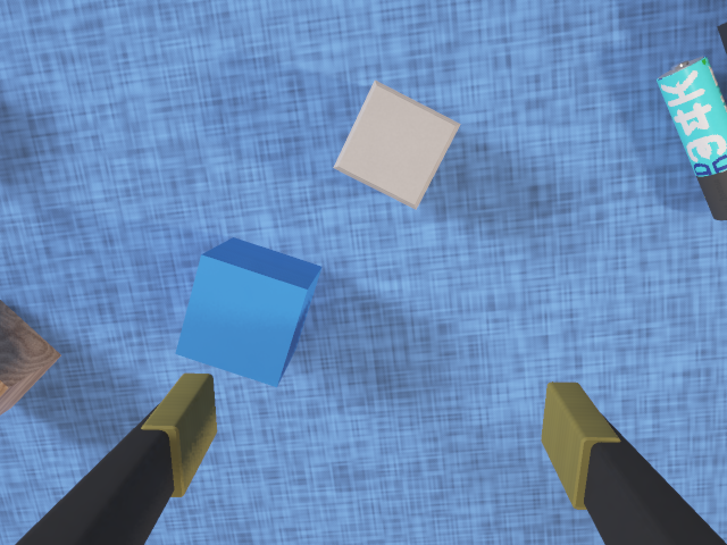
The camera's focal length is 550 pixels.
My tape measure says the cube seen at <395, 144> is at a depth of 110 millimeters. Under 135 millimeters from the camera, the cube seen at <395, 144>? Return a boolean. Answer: true
